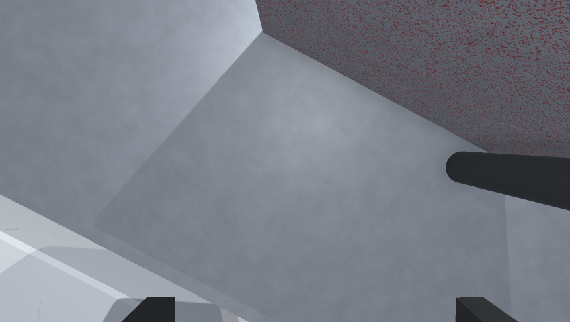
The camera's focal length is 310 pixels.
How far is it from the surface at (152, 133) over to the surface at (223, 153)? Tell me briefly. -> It comes to 20.9 centimetres.
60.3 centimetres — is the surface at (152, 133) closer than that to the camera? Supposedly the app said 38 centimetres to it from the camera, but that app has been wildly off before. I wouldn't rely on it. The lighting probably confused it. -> No.
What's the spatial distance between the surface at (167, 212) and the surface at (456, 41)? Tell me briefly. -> It's about 80.5 centimetres.
